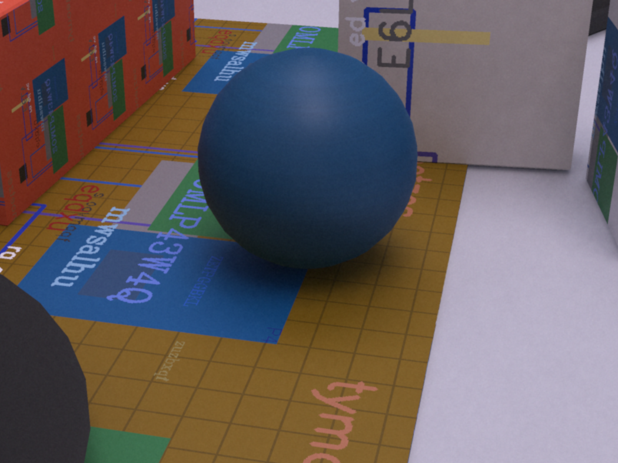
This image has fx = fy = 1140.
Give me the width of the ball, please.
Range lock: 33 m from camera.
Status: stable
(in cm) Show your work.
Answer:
33 m can't be right, so I'll go by the picture.
Distance from the camera ≈ 33.3 cm
Endpoints: (198, 158), (417, 158)
Apparent size = 417 − 198 = 219 px
Physical size = distance from the camera × apparent size ÷ focal length = 33.3 × 219 ÷ 1140 = 6.4 cm
